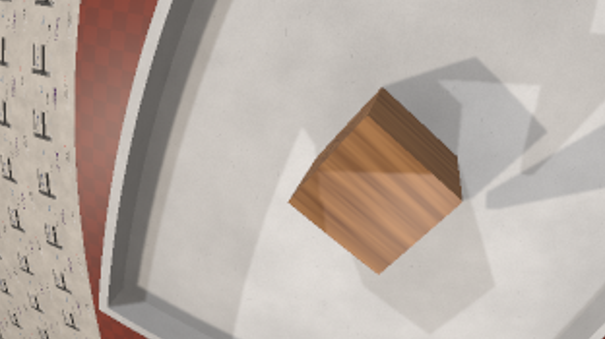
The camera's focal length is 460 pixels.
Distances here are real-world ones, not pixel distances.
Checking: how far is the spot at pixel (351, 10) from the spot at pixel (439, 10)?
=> 3.3 cm
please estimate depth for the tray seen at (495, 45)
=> 15.5 cm
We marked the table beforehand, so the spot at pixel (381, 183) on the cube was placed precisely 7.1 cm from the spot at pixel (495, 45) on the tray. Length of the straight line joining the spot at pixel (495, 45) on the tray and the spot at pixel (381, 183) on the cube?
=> 7.1 cm
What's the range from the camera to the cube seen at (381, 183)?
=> 14.7 cm
